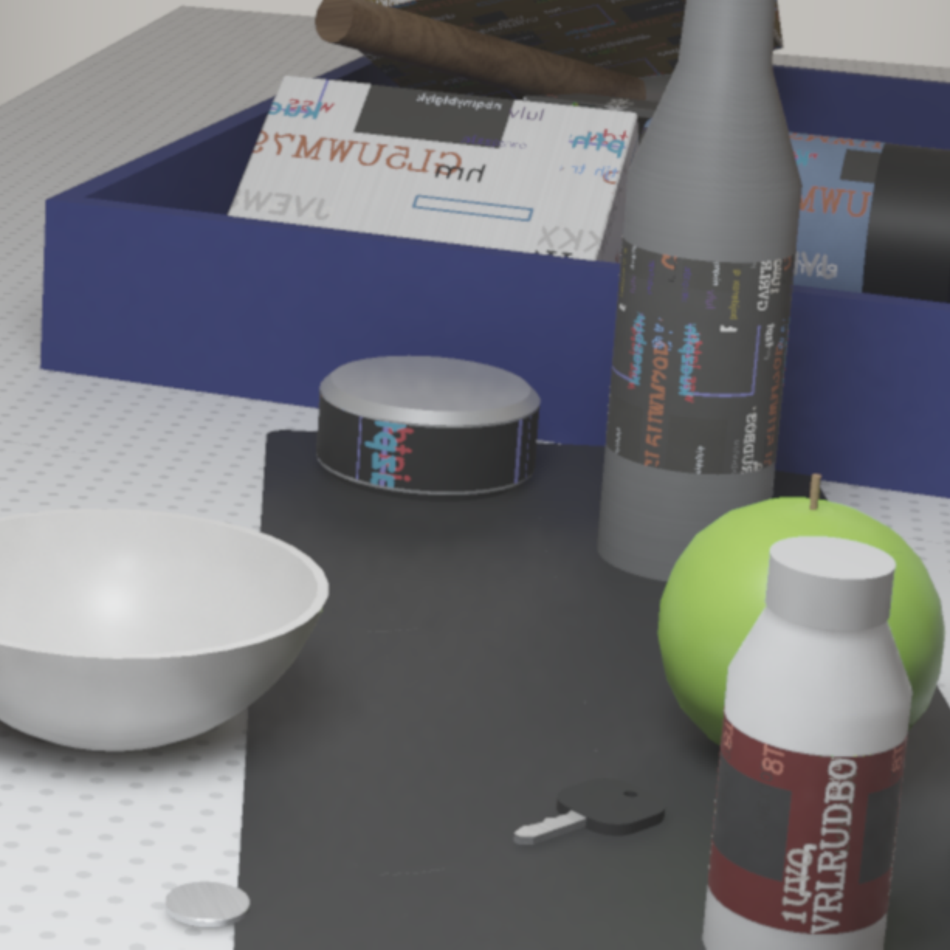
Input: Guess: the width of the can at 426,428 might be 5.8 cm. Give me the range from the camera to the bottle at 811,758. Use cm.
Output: 63.1 cm.
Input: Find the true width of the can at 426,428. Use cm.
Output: Maybe 8.3 cm.
